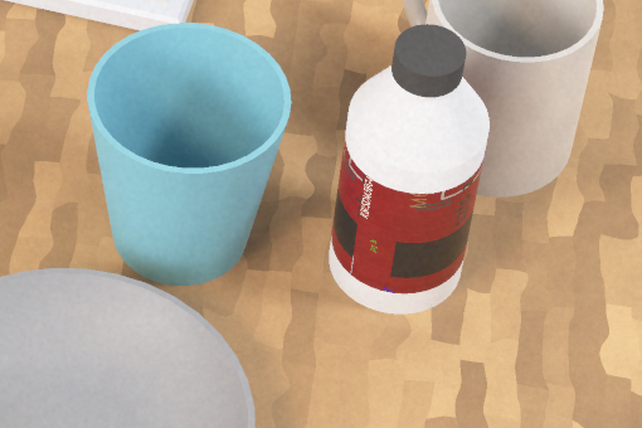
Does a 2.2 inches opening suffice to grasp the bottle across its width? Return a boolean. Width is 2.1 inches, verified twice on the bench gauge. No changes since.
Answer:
true
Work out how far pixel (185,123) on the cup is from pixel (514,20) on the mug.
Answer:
I get 6 inches.
